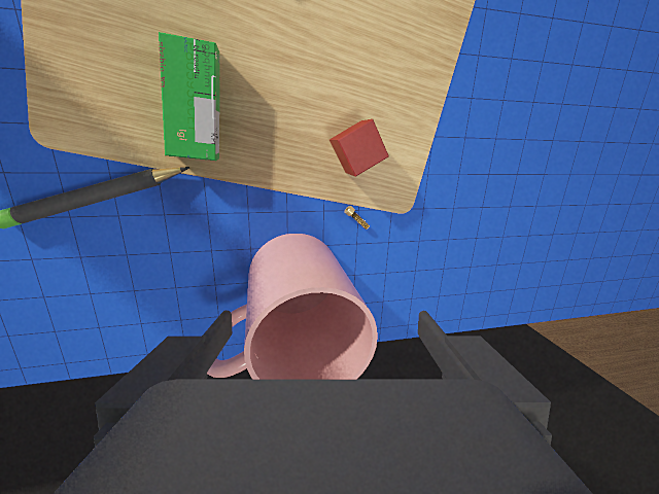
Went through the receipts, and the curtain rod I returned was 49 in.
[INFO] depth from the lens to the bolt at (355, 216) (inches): 10
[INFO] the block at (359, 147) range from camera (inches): 8
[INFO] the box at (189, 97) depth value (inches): 7
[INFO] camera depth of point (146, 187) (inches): 8
